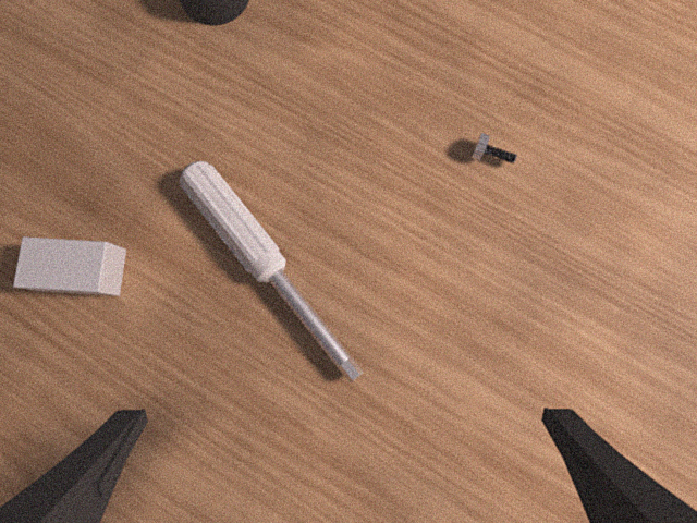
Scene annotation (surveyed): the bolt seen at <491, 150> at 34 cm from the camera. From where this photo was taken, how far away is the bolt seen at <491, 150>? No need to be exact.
34 cm.
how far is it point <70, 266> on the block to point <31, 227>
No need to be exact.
7 cm.
